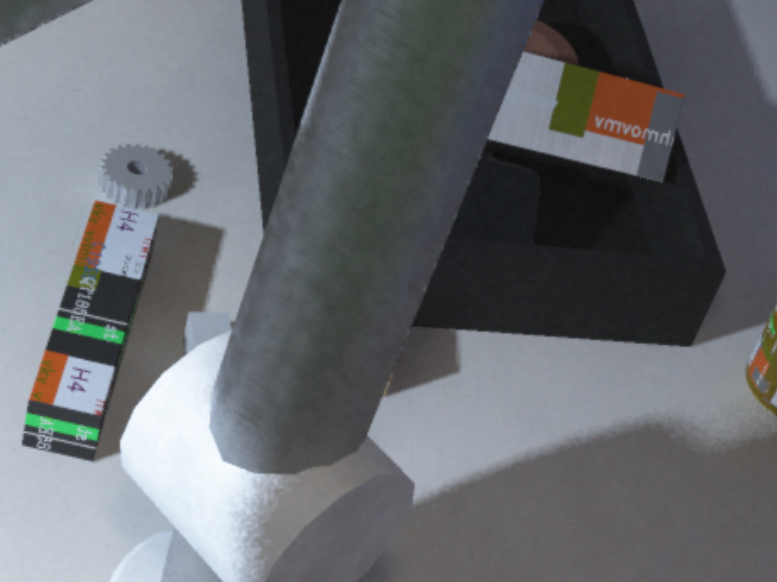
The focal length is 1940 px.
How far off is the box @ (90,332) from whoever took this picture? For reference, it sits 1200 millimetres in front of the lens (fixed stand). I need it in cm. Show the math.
Depth ~ 120.0 cm (your figure)
So the depth is 120.0 cm.
